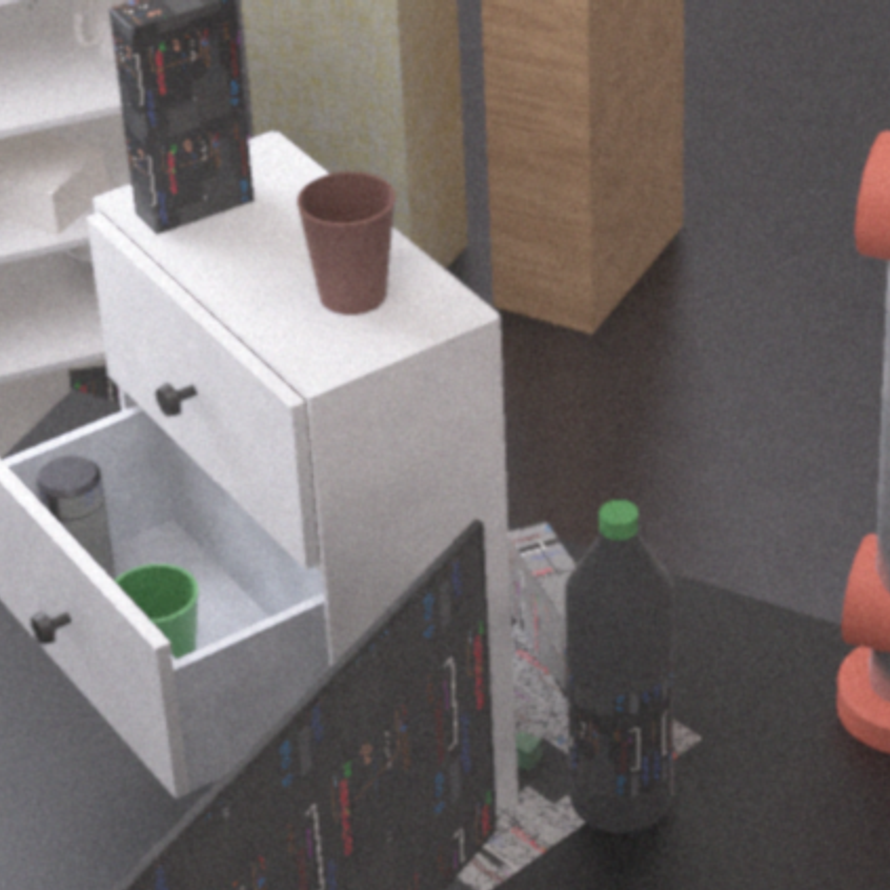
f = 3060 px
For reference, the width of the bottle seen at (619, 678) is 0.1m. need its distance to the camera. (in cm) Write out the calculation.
Physical size ≈ 10.0 cm, as given
Edges: (567, 666), (672, 666)
Apparent size = 672 - 567 = 105 px
Depth = focal length × physical size / apparent size = 3060 × 10.0 / 105 = 291.4 cm
